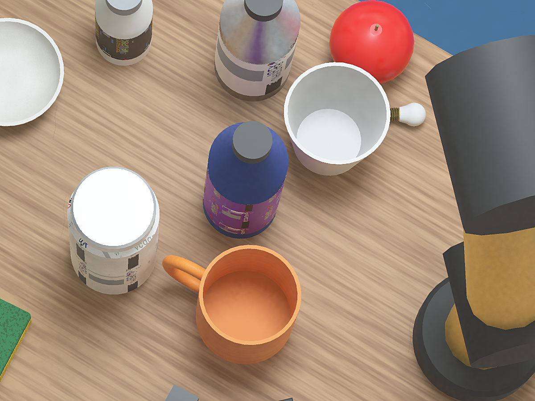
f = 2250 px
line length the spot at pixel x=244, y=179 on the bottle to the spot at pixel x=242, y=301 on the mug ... 0.5ft
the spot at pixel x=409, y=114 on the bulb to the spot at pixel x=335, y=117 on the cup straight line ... 0.2ft
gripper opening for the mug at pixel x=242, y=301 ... 0.3ft
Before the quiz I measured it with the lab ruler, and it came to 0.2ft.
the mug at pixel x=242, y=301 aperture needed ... 0.2ft
